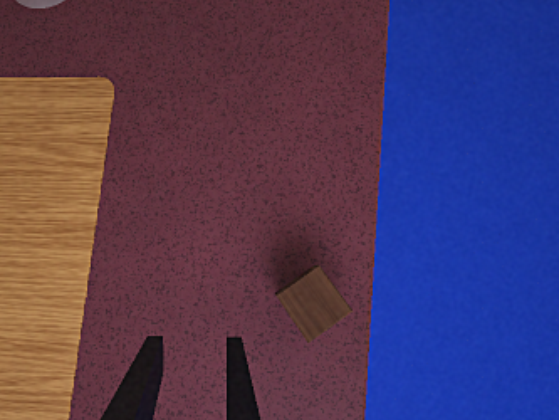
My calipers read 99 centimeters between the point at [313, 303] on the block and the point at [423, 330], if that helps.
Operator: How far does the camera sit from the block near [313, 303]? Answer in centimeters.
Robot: Approximately 24 cm.
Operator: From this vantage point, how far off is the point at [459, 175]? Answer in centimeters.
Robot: Approximately 120.7 cm.
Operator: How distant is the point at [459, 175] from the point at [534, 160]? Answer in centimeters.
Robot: Approximately 21.6 cm.
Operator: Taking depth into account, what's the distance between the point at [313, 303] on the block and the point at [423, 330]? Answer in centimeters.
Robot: 99 cm.
